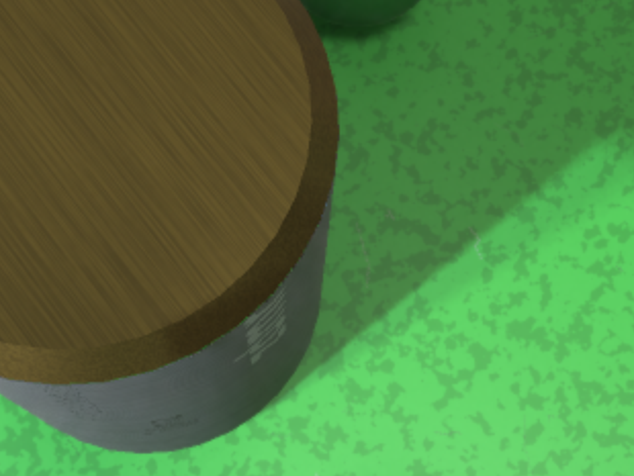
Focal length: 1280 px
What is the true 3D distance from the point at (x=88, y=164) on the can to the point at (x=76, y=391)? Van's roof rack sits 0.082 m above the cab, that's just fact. About 0.032 m
